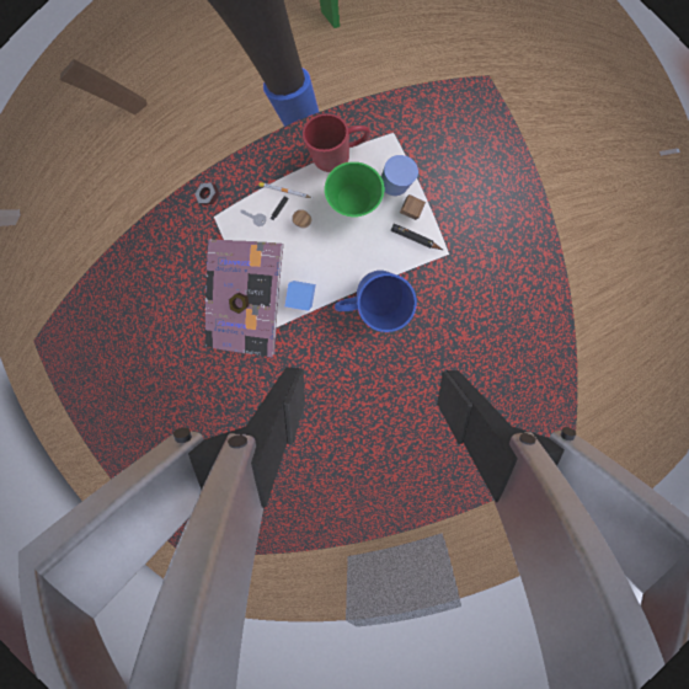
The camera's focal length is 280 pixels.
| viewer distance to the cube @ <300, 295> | 455 mm. |
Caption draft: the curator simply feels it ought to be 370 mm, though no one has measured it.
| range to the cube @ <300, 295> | 455 mm. |
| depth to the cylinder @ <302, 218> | 424 mm. |
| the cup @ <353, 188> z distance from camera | 432 mm. |
